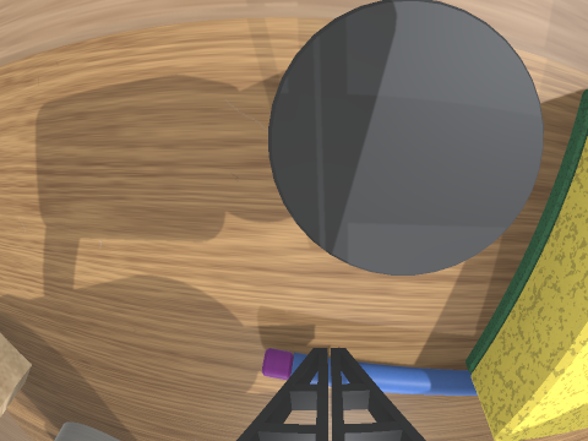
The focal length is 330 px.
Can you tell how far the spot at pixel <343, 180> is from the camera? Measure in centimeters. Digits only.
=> 3.6
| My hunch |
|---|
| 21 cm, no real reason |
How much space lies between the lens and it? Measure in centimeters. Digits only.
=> 3.6
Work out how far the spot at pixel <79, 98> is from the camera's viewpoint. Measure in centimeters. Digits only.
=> 7.8
